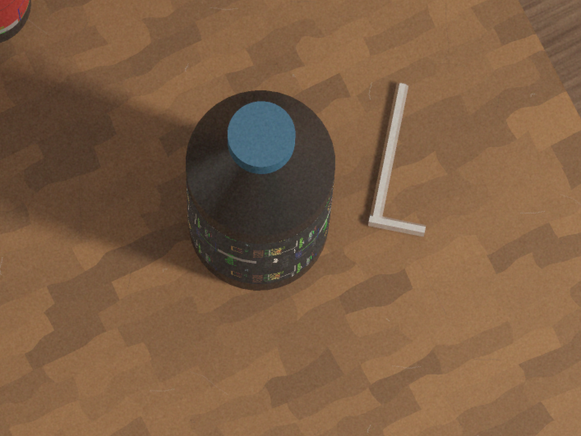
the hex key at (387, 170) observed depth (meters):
1.84
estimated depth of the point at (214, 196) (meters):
1.71
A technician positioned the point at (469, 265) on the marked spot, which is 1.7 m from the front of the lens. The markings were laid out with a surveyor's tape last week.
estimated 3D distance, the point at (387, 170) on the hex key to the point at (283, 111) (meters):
0.16
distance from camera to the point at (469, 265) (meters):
1.7
